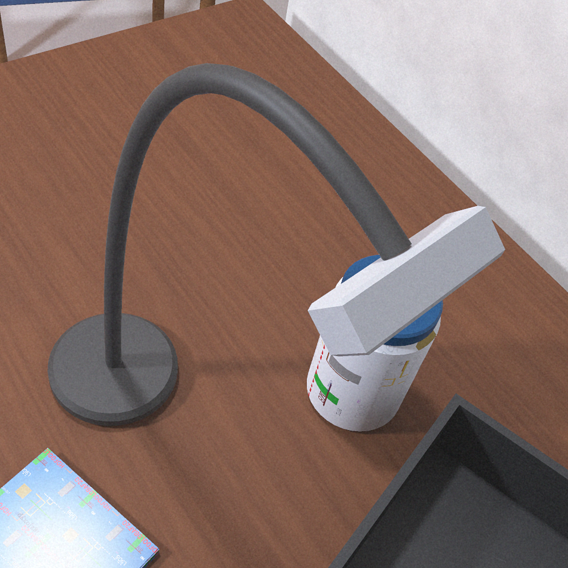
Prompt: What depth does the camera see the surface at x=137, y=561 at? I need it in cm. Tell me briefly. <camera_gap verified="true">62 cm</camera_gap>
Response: Based on your figure, 62 centimetres.

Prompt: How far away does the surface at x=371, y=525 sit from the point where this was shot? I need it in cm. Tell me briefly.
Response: 59.5 centimetres.

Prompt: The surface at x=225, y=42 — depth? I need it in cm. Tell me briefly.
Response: That's 105.3 centimetres.

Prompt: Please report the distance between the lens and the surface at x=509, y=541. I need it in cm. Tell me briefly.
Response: 68 centimetres from the camera.

